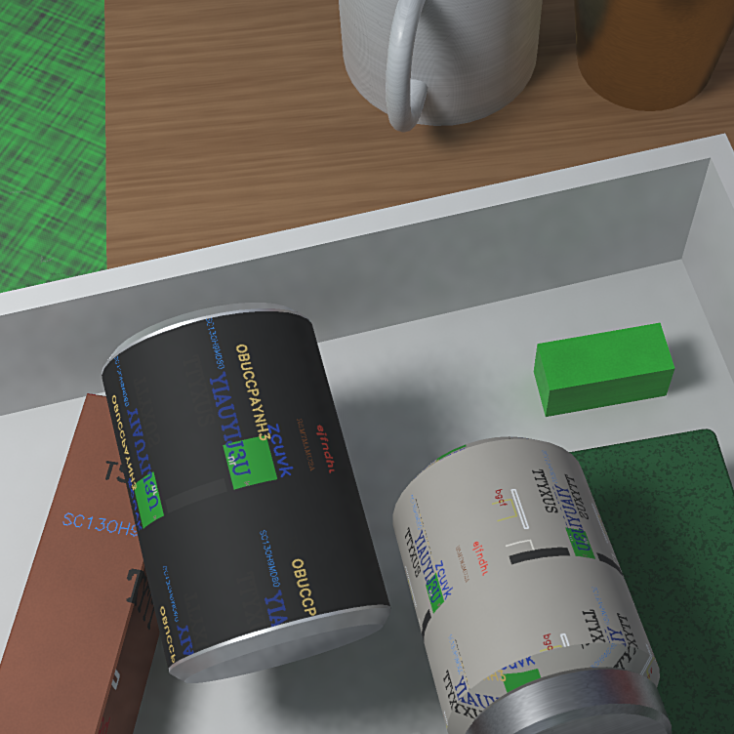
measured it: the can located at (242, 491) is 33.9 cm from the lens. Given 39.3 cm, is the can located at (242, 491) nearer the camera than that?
Yes.
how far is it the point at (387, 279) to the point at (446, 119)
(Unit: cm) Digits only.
9
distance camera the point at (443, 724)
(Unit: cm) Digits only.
39.4
